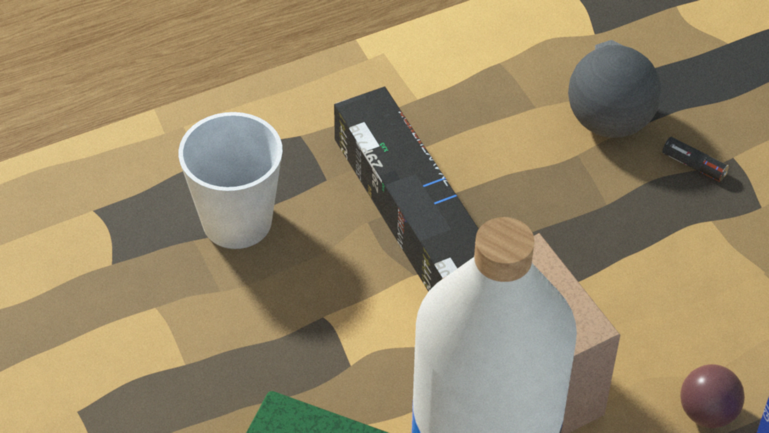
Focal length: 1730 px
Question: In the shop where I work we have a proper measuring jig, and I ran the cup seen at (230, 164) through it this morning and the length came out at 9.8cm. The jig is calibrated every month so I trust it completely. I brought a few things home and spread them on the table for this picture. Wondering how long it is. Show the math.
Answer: Real size = 9.8 cm (given)
There's nothing to calculate: the length is 9.8 cm.
